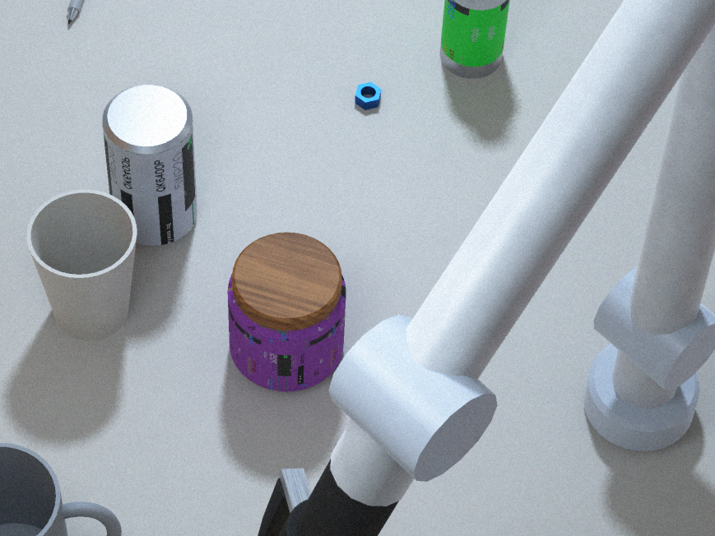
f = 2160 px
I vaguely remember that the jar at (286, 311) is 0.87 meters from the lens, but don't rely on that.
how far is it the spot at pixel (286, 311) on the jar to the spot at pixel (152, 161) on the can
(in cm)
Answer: Approx. 15.7 cm
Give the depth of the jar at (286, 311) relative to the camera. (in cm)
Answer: Approx. 151.3 cm
